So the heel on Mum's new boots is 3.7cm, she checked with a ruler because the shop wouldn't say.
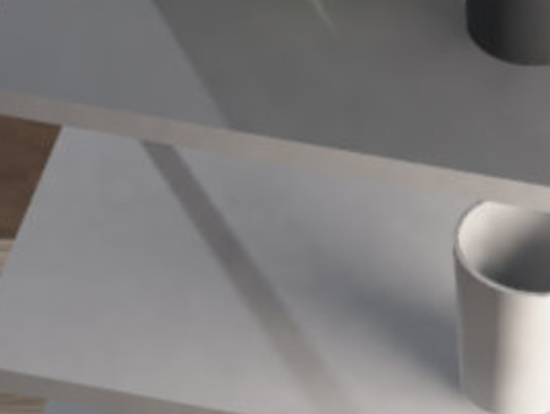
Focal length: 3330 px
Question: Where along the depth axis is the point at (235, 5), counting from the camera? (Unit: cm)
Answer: 167cm.

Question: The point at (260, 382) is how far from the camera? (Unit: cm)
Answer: 173cm.

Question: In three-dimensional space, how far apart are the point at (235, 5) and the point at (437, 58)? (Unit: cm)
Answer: 11cm.

